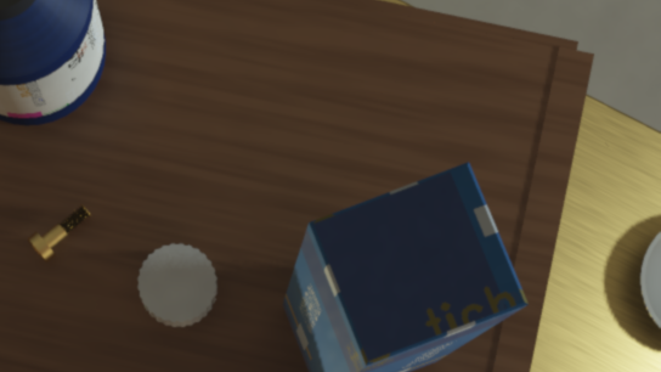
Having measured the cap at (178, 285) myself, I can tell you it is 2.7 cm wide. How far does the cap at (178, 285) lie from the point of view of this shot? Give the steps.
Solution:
Physical size = 2.7 cm (your figure)
Endpoints: (139, 285), (216, 285)
Apparent size = 216 − 139 = 77 px
Focal length ≈ 1880 px
Depth = focal length × physical size / apparent size = 1880 × 2.7 / 77 = 65.9 cm
